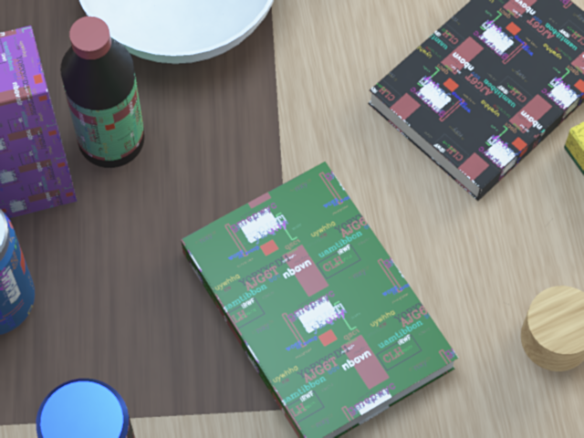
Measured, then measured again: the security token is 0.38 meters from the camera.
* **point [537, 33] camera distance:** 1.41 meters
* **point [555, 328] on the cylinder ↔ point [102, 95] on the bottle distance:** 0.39 meters
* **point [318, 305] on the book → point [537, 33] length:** 0.31 meters
